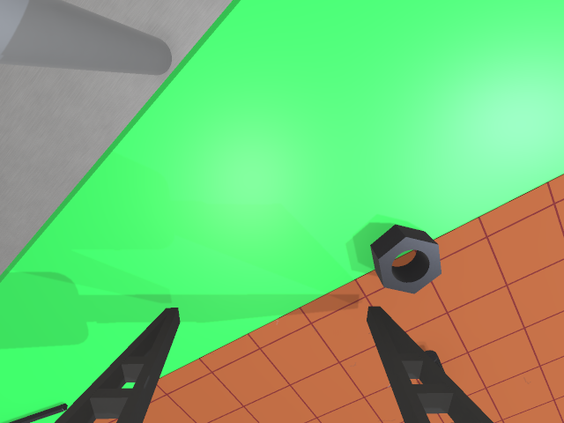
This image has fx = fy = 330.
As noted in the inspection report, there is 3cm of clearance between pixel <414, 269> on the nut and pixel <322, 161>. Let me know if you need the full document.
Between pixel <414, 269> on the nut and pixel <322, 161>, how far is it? 3cm
